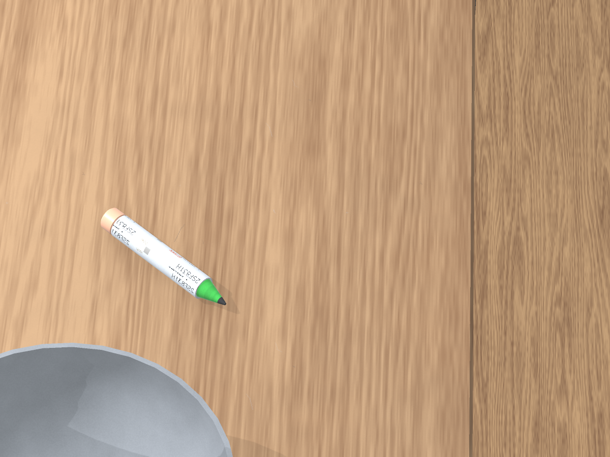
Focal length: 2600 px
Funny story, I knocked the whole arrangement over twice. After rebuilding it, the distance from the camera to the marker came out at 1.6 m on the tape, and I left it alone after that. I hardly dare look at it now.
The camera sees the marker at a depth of 1.6 m.
